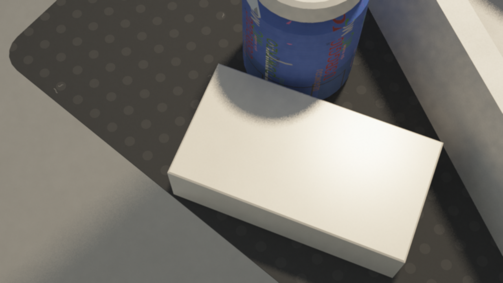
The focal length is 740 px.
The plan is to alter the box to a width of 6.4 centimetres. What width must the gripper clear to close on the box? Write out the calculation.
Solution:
Distance ≈ 36.8 cm
Endpoints: (280, 234), (327, 102)
Apparent size = √((327 - 280)² + (234 - 102)²) = 140 px
Real size = distance × apparent size / focal length = 36.8 × 140 / 740 = 7.0 cm
